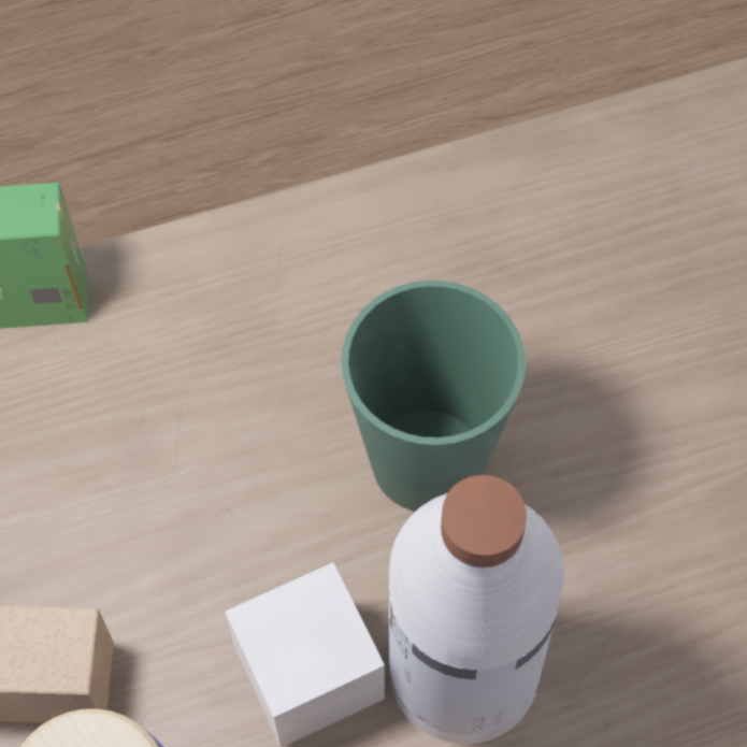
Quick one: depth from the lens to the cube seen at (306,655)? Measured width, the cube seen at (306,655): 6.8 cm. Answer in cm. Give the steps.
True size = 6.8 cm (given)
Edges: (249, 681), (365, 628)
Apparent size = √((365 − 249)² + (681 − 628)²) = 128 px
Focal length ≈ 1750 px
Distance = focal length × true size / apparent size = 1750 × 6.8 / 128 = 93.0 cm
